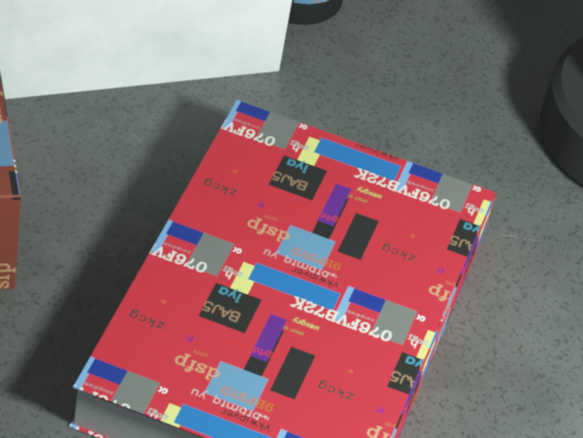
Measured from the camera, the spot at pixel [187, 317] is 37 inches away.
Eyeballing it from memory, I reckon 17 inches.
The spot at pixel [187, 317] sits 37 inches from the camera.
